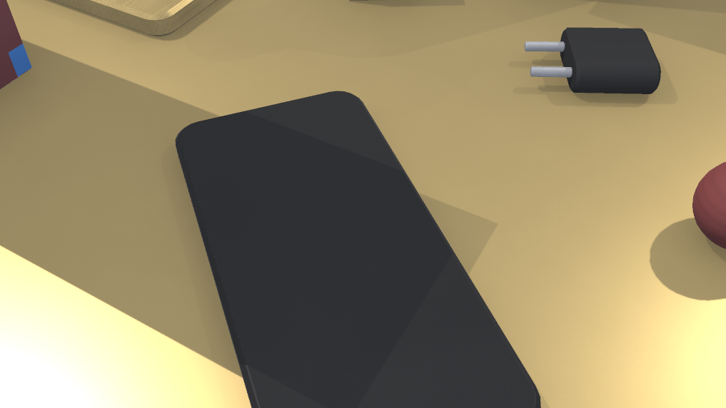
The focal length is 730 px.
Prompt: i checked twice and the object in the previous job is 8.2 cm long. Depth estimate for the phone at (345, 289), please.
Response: 22.8 cm

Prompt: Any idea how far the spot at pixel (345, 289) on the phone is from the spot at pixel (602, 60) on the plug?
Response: 15.5 cm

